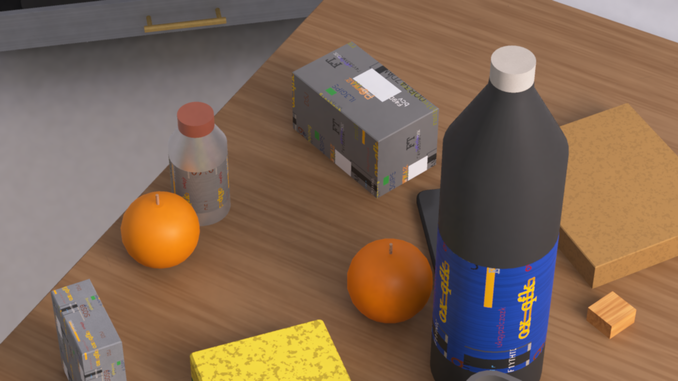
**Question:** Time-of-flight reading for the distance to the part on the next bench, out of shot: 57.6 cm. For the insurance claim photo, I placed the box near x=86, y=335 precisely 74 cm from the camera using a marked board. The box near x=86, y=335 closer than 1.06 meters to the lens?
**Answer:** Yes

